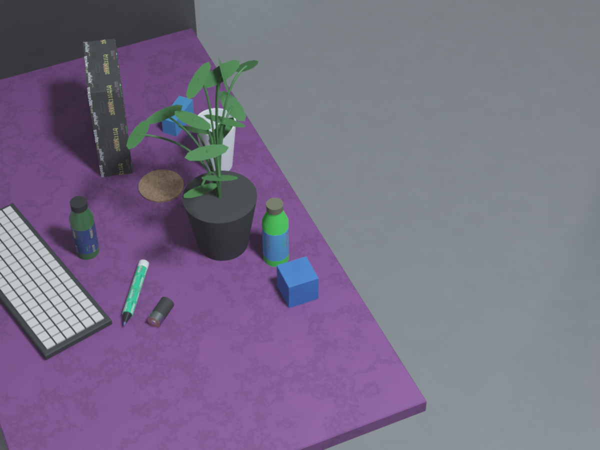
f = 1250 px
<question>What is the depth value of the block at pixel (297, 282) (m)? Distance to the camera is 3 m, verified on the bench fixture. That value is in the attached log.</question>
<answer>3 m.</answer>
